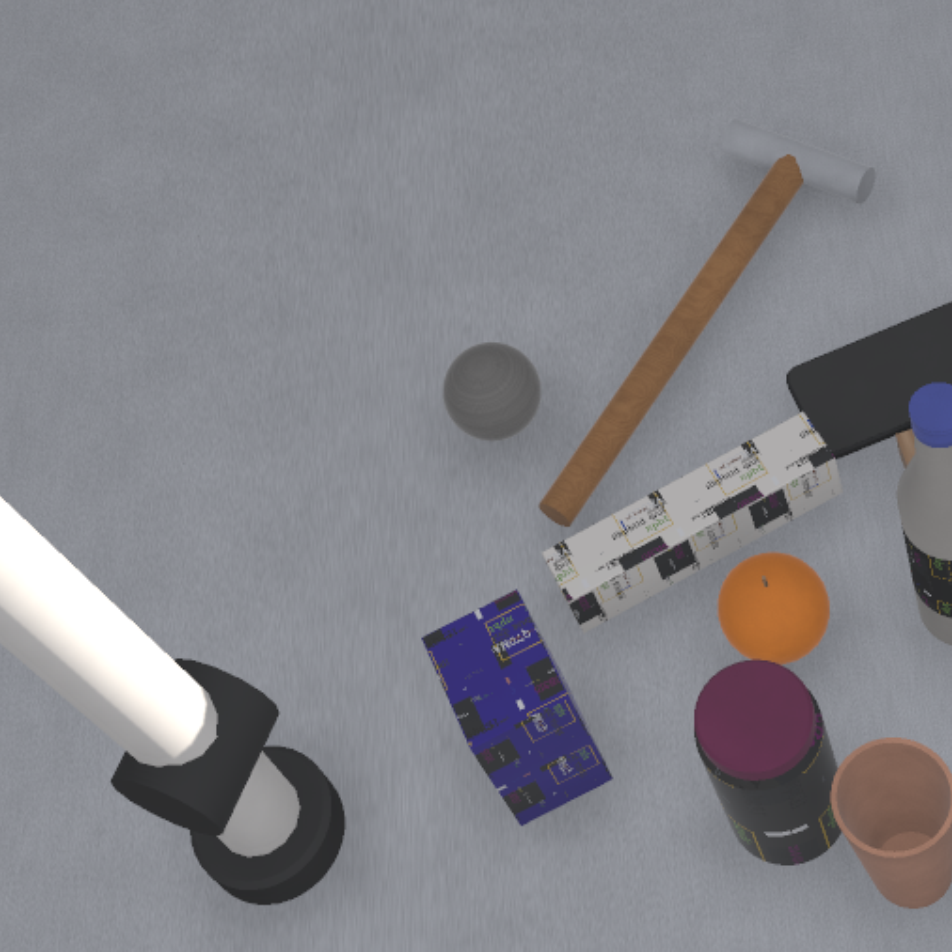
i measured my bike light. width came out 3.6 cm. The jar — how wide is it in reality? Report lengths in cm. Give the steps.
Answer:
Depth ~ 111.3 cm
Edges: (712, 782), (828, 743)
Apparent size = sqrt((828 - 712)**2 + (782 - 743)**2) = 122 px
Focal length ~ 2090 px
True size = depth * apparent size / focal length = 111.3 * 122 / 2090 = 6.5 cm
